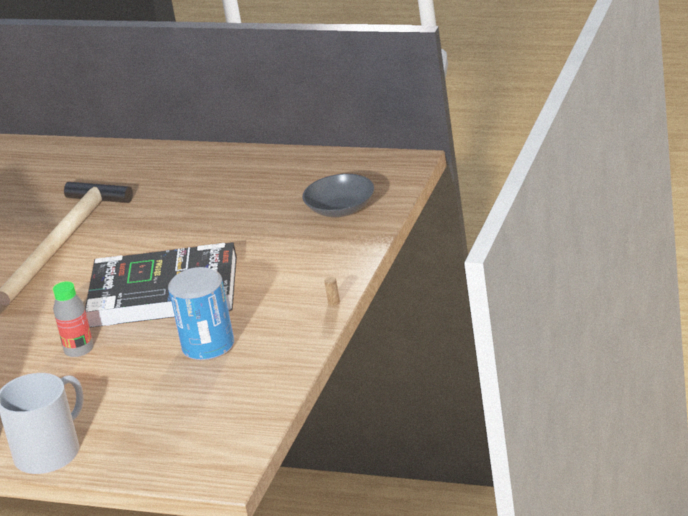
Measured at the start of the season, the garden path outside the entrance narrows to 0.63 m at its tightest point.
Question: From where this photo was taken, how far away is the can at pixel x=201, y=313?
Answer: About 2.85 m

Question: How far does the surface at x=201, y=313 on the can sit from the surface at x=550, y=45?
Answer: About 2.39 m

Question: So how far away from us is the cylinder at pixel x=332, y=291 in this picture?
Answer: About 2.95 m

